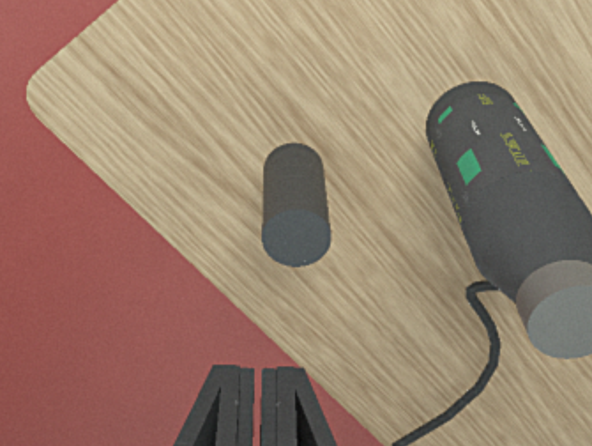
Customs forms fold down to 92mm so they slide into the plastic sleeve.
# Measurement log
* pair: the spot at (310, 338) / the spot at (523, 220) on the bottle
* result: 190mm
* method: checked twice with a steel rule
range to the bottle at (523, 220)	252mm
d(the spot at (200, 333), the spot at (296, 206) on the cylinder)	139mm
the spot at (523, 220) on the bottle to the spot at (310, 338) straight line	190mm
